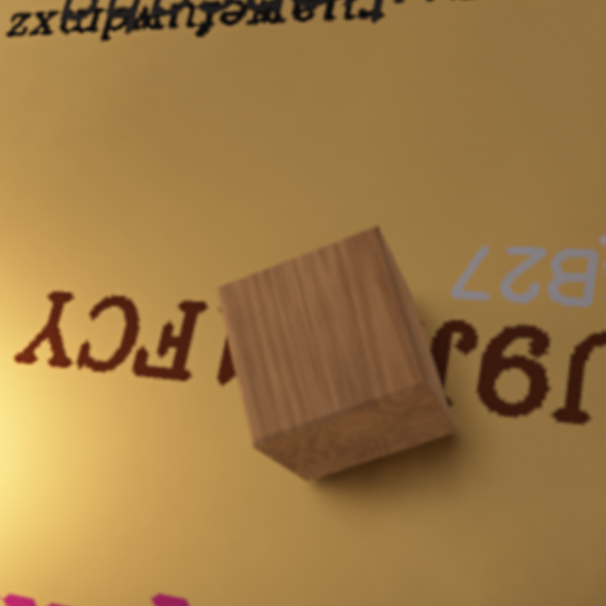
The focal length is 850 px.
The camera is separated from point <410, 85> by 9.6 inches.
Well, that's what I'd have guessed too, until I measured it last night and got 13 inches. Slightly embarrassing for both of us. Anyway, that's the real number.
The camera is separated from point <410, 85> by 13 inches.
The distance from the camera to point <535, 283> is 11.2 inches.
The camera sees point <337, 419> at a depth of 9.2 inches.
